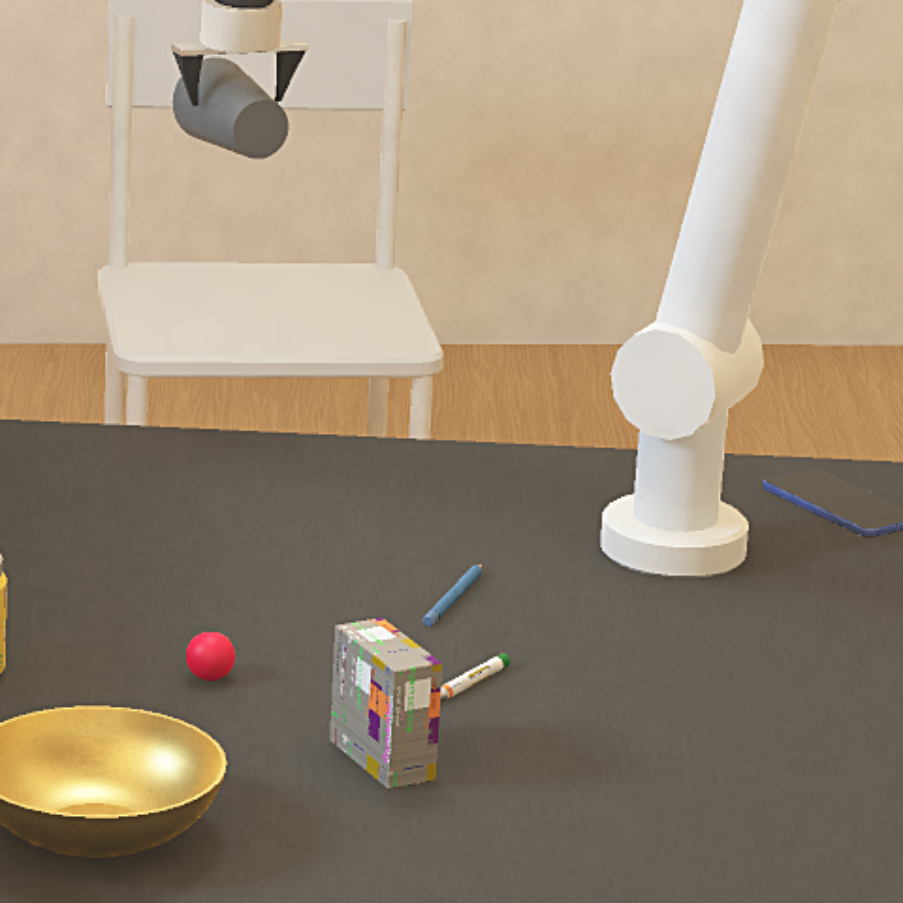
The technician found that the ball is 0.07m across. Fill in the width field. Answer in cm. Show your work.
True span: about 7.0 cm (from the question)
There's nothing to calculate: the width is 7.0 cm.
